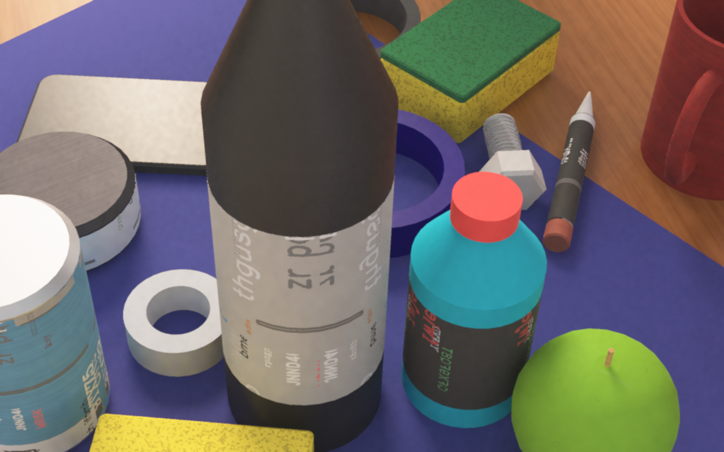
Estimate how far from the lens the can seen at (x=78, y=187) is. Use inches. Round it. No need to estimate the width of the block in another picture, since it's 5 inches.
25
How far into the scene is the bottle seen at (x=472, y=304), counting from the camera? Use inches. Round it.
21
